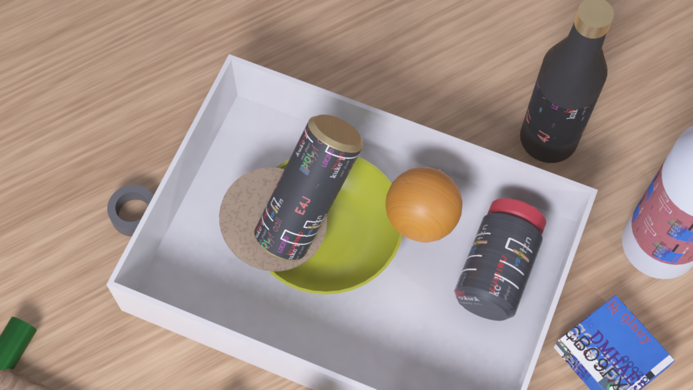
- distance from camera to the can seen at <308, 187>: 38.5 inches
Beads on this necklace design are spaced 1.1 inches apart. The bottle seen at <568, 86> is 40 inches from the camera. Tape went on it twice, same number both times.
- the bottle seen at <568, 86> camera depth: 40 inches
